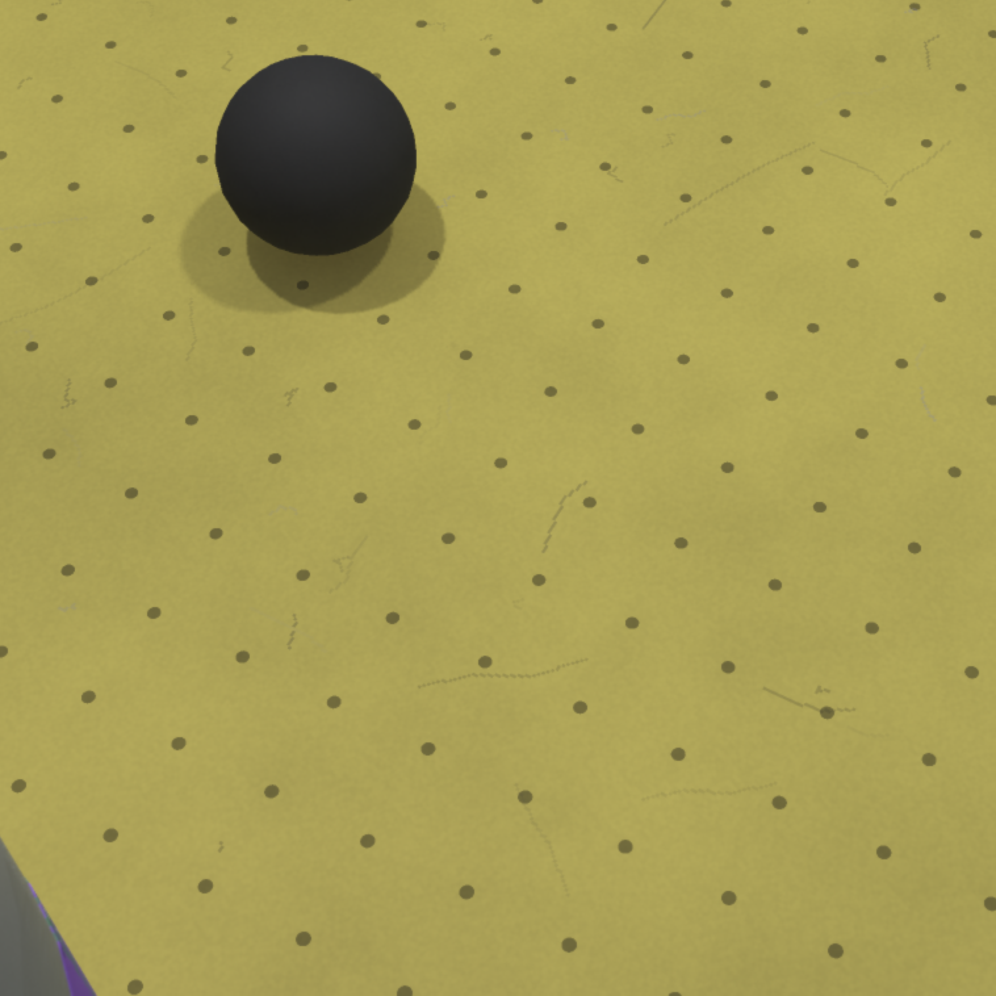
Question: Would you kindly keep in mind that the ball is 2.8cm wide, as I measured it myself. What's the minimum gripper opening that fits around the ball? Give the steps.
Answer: Actual size ≈ 2.8 cm (from the question)
There's nothing to calculate: the width is 2.8 cm.
